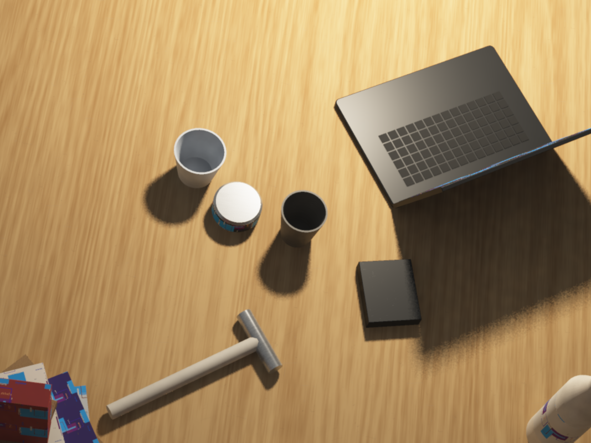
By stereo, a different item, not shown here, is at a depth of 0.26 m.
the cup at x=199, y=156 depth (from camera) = 2.46 m.
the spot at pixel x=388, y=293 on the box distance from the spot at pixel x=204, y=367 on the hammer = 0.34 m.
